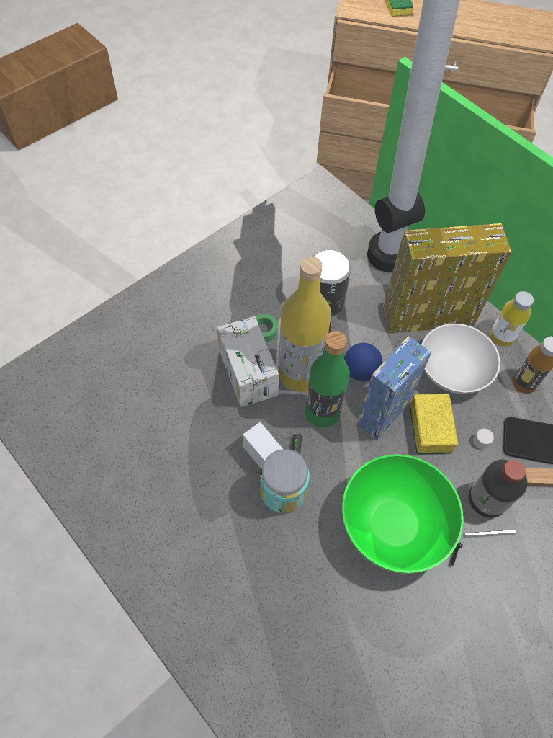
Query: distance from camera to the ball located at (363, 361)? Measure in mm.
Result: ~1114 mm
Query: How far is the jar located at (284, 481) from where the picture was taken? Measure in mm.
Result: ~974 mm
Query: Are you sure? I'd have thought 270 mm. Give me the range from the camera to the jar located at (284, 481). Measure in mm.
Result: ~974 mm
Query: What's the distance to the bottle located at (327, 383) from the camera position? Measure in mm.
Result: ~993 mm
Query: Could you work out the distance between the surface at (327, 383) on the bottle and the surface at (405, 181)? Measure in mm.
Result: ~378 mm
